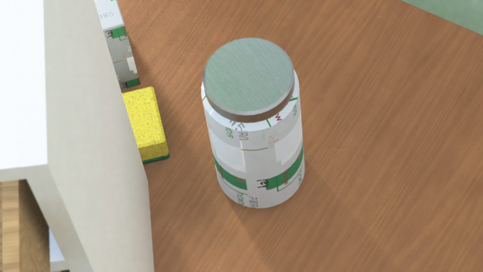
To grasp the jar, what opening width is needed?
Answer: My estimate is 7.1 centimeters.
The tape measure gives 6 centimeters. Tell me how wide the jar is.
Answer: The stated value is 6 centimeters.
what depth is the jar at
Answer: It's 79.3 centimeters away.
